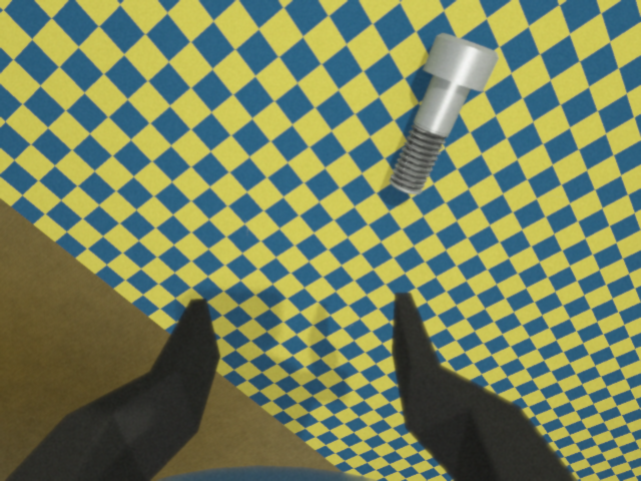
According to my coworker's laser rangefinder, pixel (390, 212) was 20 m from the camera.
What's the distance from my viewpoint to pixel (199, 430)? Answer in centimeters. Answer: 140.2 centimetres
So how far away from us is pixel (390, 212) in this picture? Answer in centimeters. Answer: I think there's been a mix-up: it looks like 20.2 centimetres, not 20 m.
